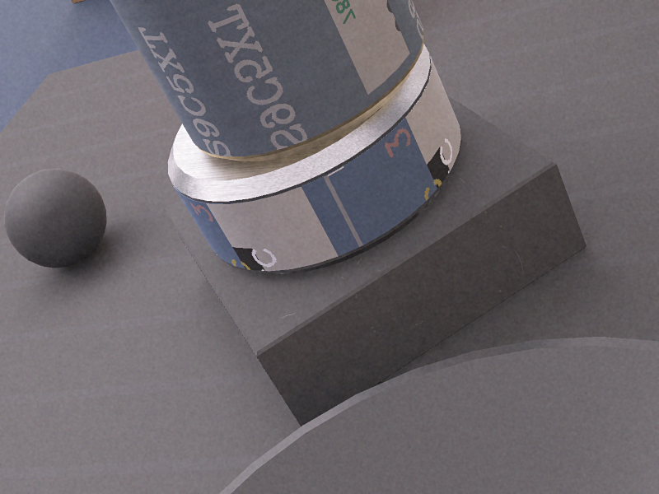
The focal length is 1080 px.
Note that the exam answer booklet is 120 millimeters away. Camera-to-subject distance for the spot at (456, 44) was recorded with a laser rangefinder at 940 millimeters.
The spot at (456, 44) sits 940 millimeters from the camera.
